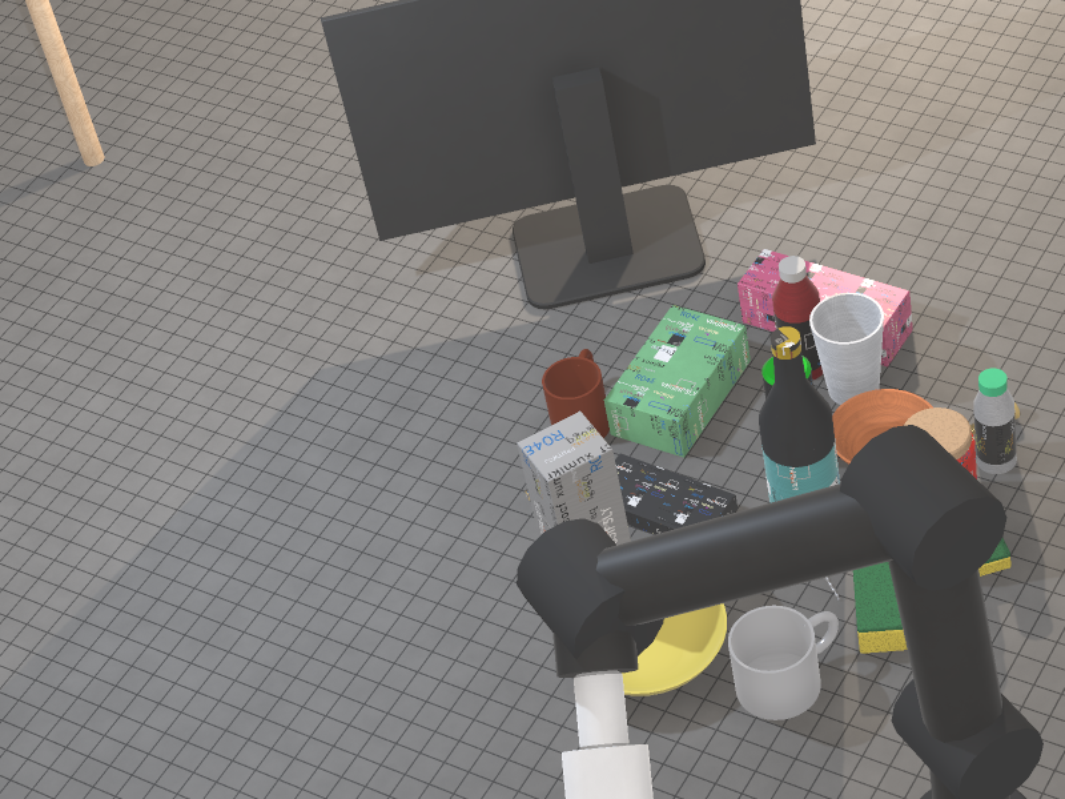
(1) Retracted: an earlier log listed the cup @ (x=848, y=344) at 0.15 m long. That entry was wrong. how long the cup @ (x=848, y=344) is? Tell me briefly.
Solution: Maybe 0.11 m.
